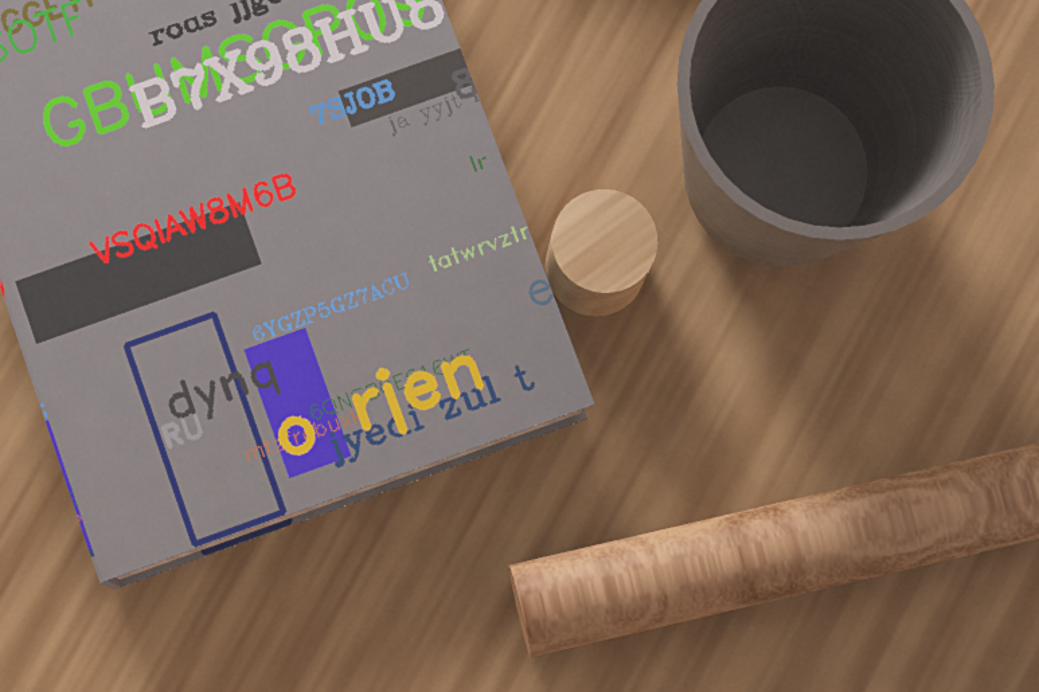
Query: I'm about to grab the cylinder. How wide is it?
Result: about 0.027 meters
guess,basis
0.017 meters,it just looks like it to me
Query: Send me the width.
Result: about 0.027 meters
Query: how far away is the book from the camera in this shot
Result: about 0.693 meters
